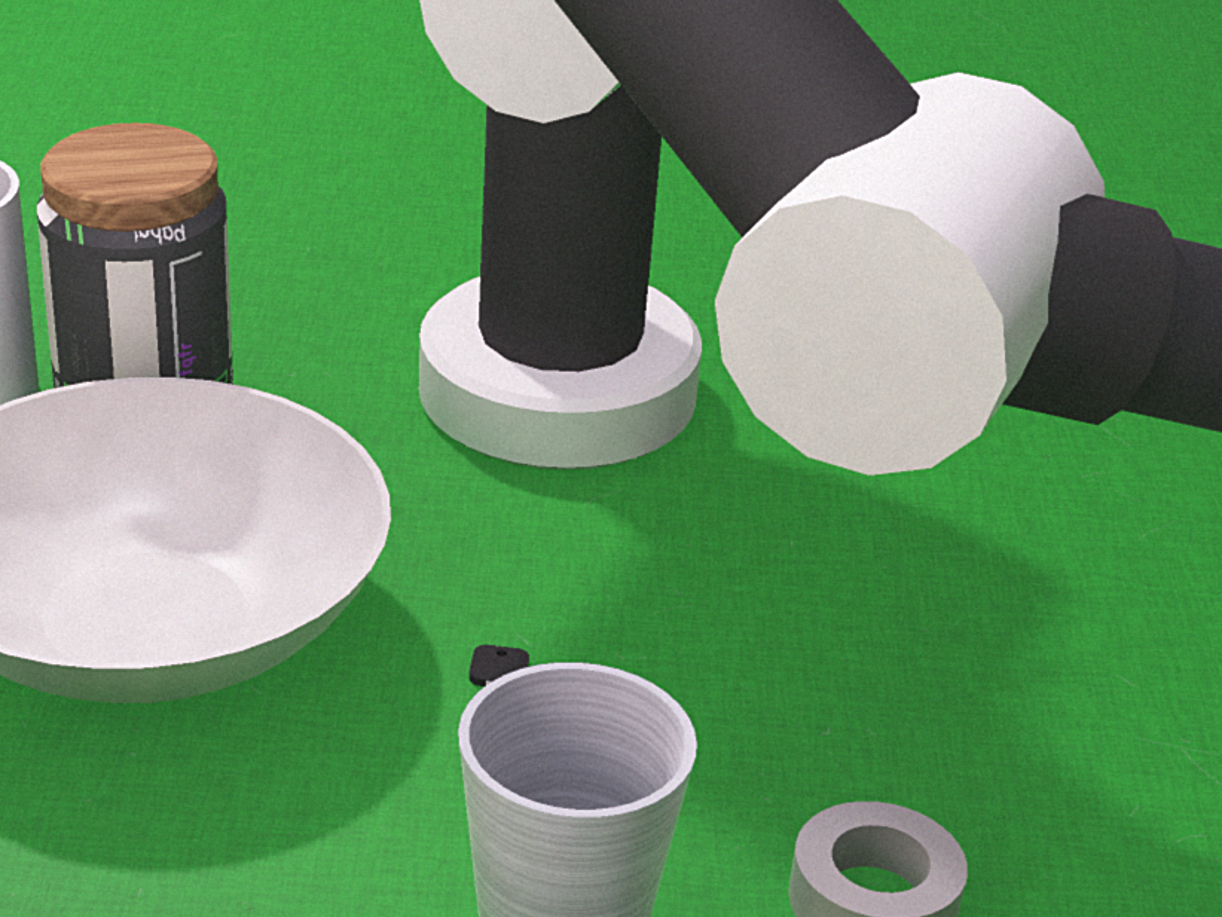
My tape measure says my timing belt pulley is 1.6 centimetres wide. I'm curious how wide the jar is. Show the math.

Distance from the camera: about 91.4 cm
Edge pixels: (42, 259), (228, 252)
Apparent size = sqrt((228 - 42)^2 + (259 - 252)^2) = 186 px
Focal length: about 2250 px
Physical size = distance from the camera * apparent size / focal length = 91.4 * 186 / 2250 = 7.6 cm
